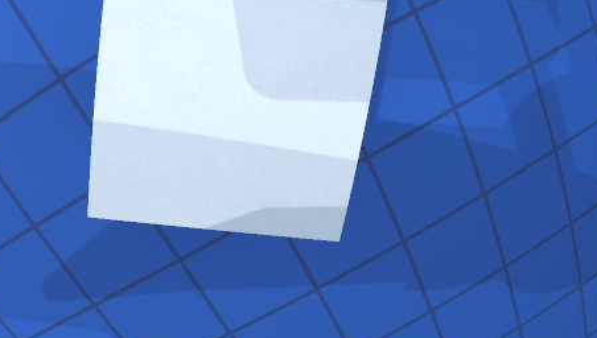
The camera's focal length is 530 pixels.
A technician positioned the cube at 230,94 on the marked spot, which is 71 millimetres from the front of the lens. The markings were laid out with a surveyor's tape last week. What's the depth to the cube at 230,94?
It's 71 millimetres away.
